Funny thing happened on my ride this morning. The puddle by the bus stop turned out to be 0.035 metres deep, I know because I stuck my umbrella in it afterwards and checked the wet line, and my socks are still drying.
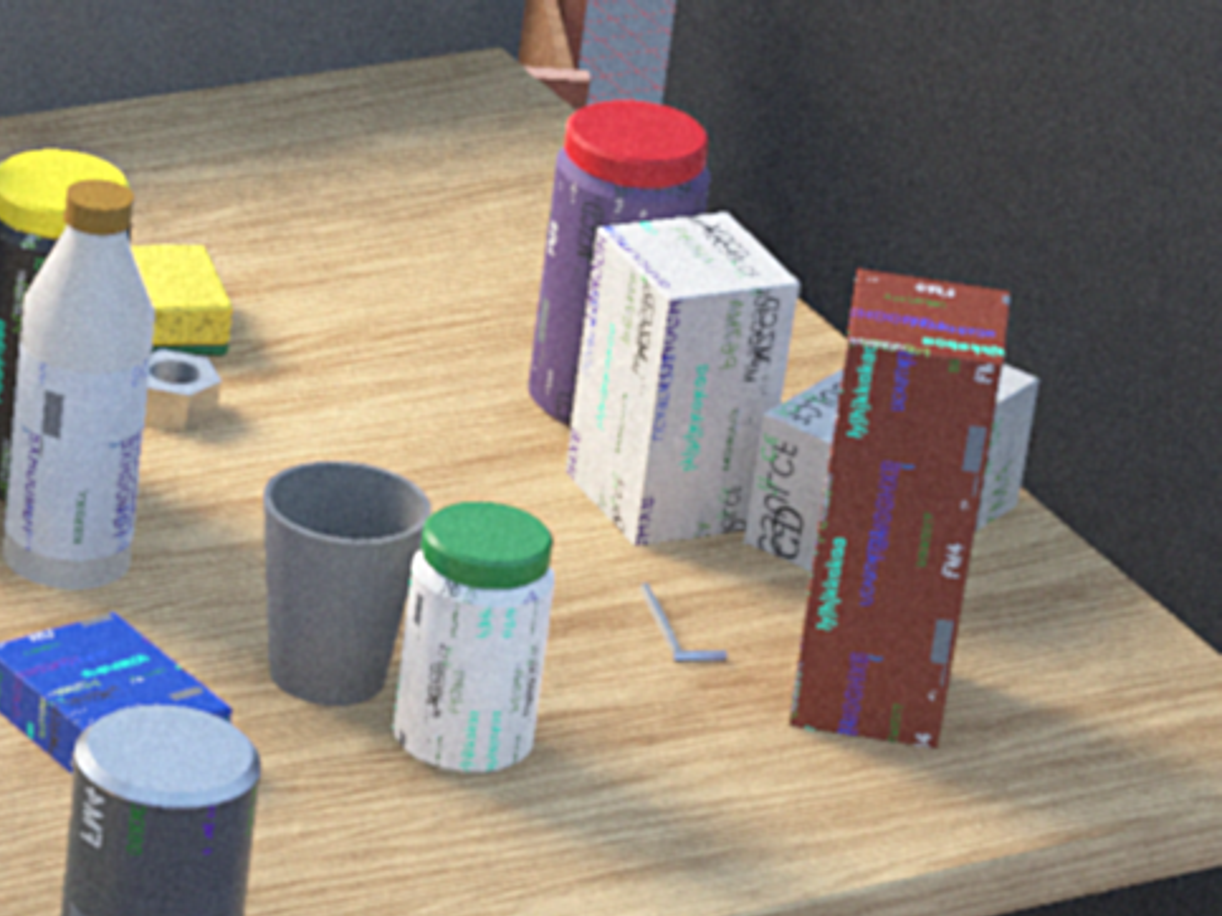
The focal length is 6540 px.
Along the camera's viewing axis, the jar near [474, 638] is 2.8 metres out.
